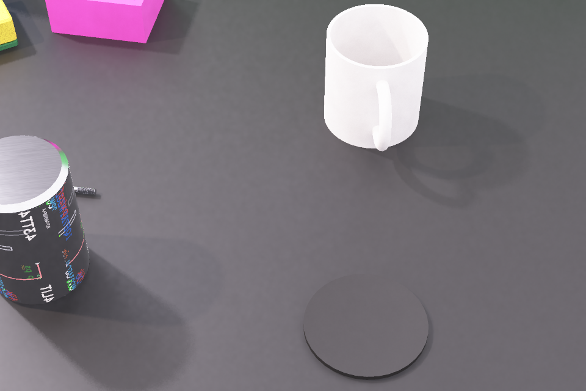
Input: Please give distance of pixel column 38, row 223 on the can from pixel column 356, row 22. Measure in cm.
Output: They're about 33 centimetres apart.
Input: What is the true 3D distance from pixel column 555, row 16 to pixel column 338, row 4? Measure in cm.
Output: approx 21 centimetres
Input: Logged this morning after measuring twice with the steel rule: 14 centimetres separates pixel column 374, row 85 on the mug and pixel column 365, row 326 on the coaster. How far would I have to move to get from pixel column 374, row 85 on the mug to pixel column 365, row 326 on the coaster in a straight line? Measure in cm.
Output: 14 centimetres
